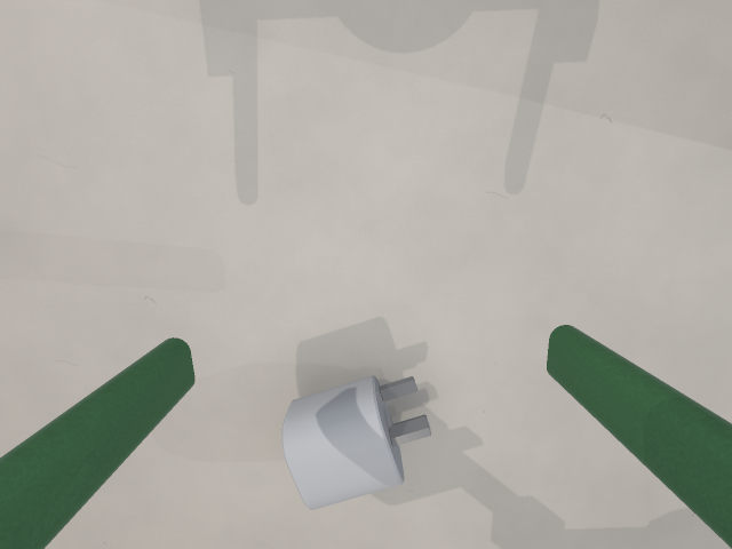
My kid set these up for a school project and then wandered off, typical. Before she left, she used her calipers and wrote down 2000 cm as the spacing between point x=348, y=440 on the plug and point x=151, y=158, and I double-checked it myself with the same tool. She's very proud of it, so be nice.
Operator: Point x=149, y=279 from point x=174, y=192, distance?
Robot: Roughly 4.4 cm in a straight line.
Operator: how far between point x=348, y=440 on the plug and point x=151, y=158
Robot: Roughly 14.9 cm. The 2000 cm figure must have the wrong number or unit.
